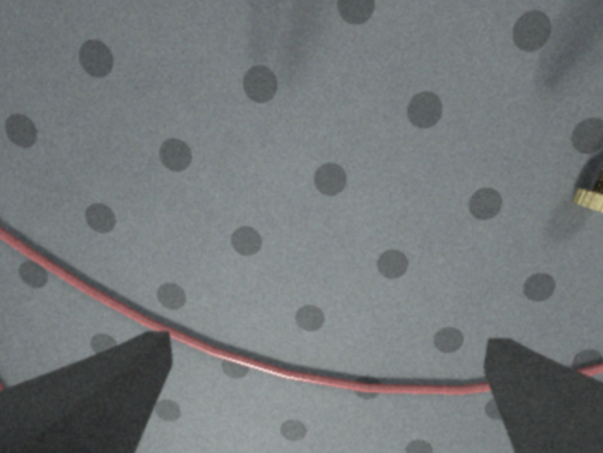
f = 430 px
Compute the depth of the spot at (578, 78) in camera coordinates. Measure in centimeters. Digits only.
13.5
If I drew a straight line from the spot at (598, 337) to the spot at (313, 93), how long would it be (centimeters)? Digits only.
14.1
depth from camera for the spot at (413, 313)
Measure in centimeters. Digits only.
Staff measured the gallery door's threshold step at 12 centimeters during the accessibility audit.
16.3
